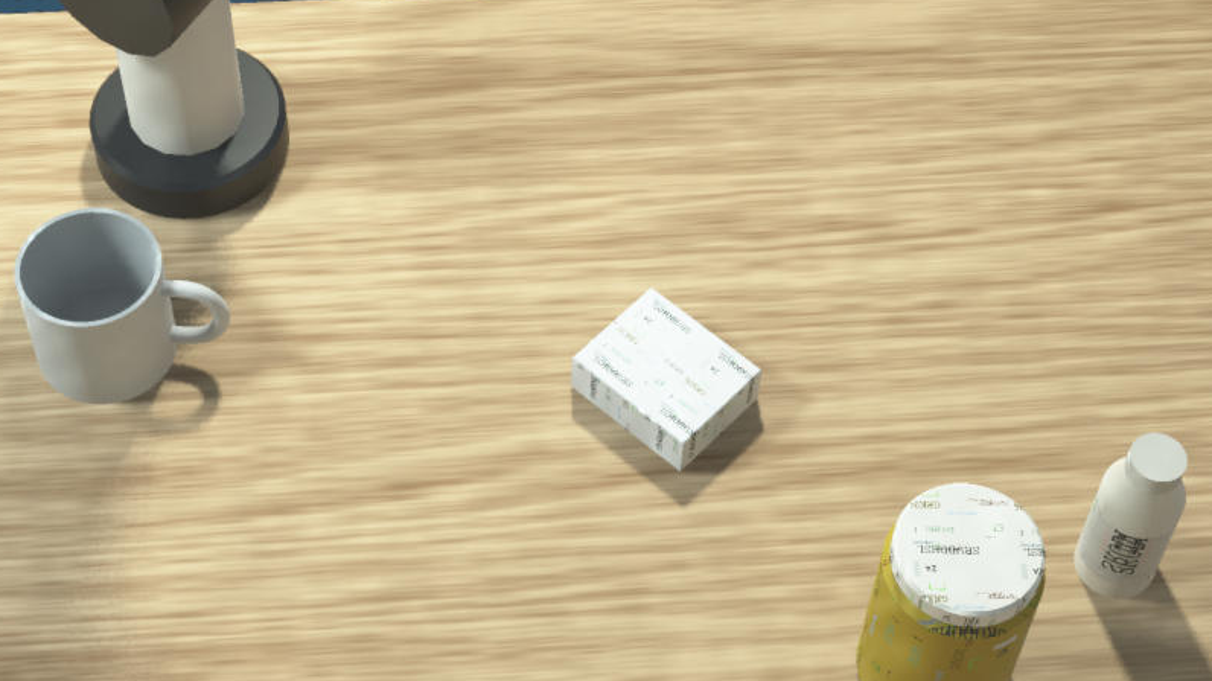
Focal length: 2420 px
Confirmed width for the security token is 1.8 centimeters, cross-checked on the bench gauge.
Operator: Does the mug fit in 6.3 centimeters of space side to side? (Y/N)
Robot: N
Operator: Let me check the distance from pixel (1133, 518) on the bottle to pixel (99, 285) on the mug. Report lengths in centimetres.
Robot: approx. 61.8 centimeters
